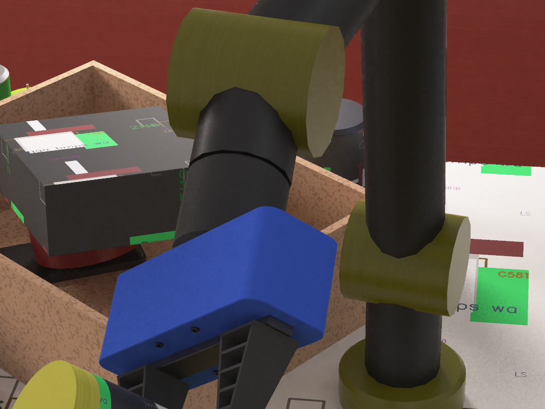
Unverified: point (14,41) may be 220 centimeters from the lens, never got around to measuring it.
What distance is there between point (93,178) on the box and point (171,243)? 26 centimeters or so.
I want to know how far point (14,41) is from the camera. Roughly 223 centimeters from the viewpoint.
